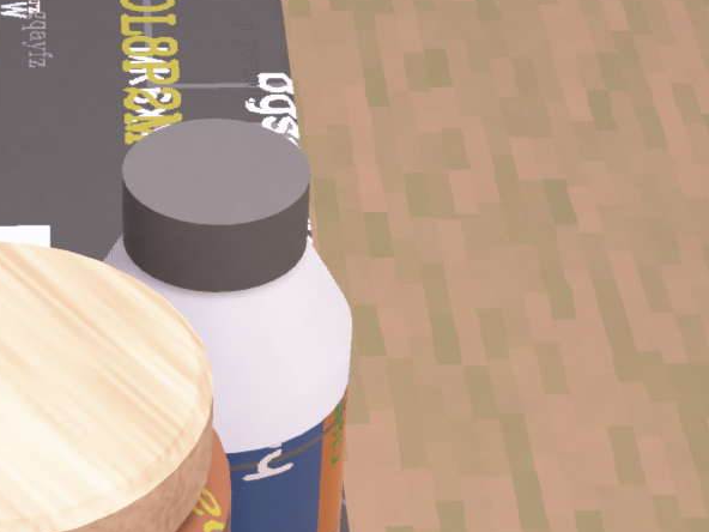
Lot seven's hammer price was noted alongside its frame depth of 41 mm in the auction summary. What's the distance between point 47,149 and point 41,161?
5 mm
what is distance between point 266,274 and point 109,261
29 mm
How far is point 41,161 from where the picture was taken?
582 mm
